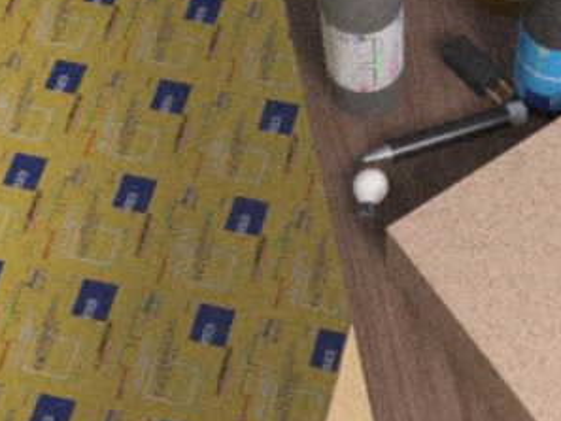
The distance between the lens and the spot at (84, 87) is 1982 mm.
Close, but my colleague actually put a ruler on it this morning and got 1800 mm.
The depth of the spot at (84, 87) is 1800 mm.
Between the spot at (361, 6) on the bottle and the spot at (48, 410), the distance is 969 mm.
